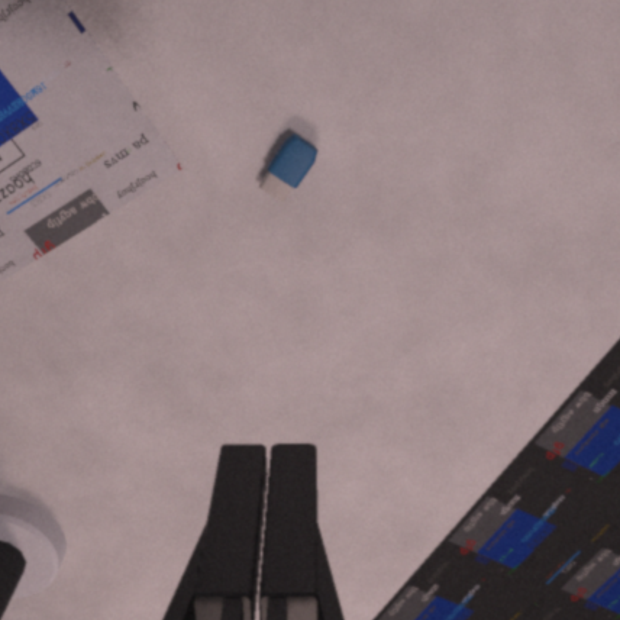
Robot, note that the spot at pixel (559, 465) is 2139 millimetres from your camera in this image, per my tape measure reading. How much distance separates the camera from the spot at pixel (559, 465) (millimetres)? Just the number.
2139
